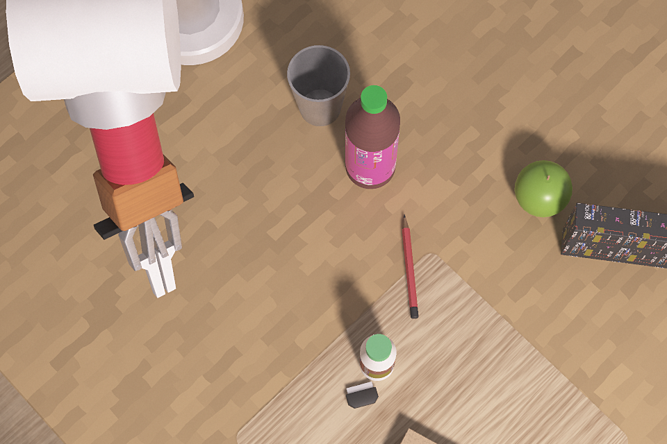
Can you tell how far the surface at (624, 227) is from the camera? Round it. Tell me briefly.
About 140 cm.

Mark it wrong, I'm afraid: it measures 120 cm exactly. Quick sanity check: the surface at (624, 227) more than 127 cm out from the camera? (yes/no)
No.

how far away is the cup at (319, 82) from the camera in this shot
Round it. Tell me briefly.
The depth is 133 cm.

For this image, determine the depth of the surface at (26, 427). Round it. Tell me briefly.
203 cm.

